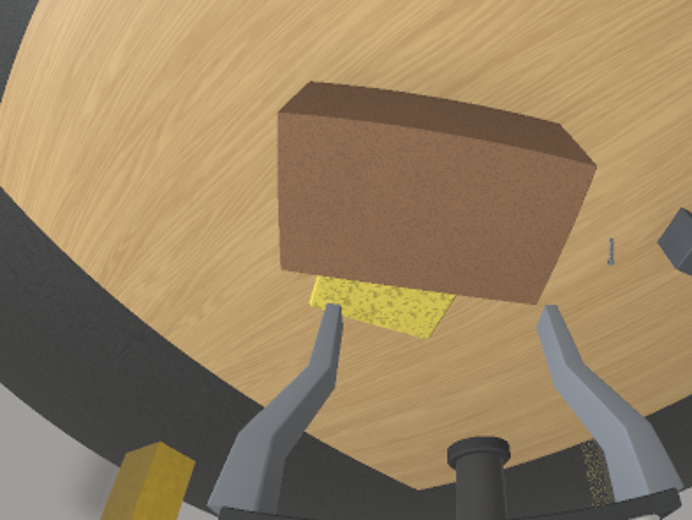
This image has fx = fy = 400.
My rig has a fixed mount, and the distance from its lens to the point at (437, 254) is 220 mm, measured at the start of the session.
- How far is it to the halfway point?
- 110 mm
